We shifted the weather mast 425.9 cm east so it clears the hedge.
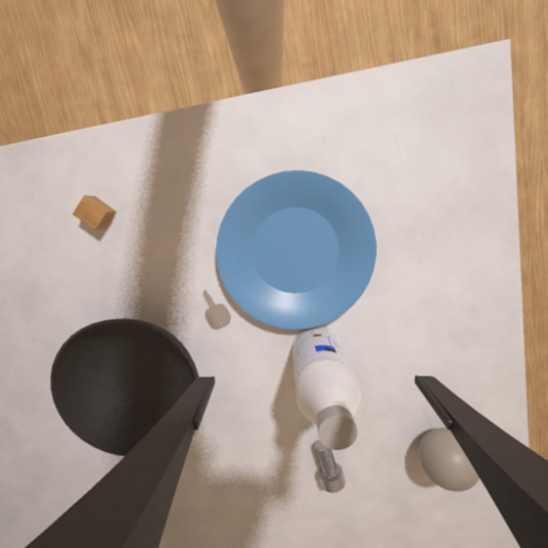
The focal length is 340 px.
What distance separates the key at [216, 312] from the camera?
approximately 40.3 cm

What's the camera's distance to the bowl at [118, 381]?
approximately 42.1 cm

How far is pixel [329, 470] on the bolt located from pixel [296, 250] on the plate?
approximately 27.4 cm

